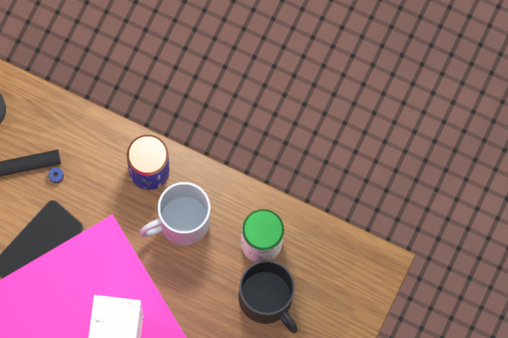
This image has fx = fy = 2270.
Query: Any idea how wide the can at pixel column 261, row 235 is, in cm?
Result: roughly 7 centimetres
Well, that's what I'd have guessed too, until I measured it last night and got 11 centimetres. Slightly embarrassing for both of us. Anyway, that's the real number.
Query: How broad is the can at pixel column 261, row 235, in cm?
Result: 11 centimetres
